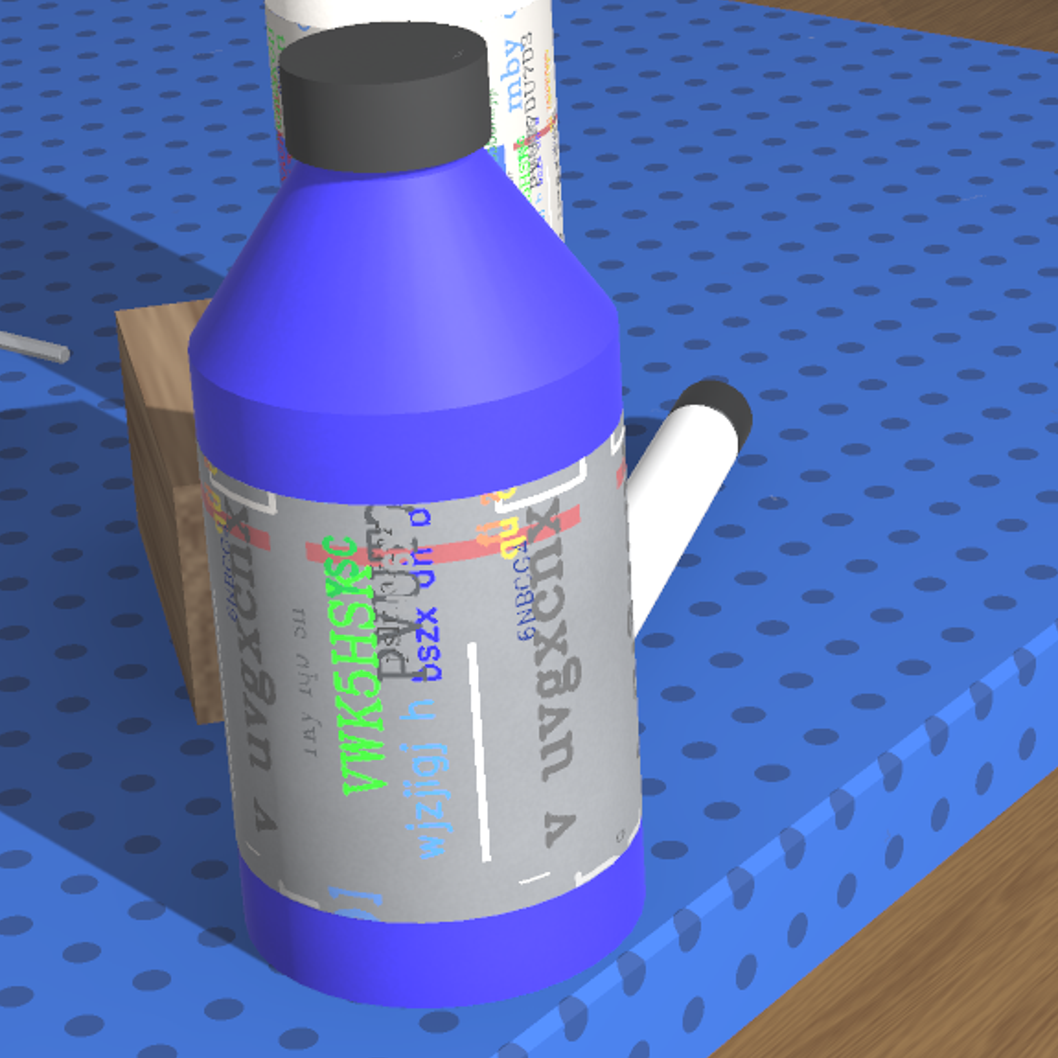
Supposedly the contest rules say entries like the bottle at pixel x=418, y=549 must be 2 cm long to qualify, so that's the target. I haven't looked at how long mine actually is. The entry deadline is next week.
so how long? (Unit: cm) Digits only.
14.8

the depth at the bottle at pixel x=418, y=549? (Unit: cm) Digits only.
50.6

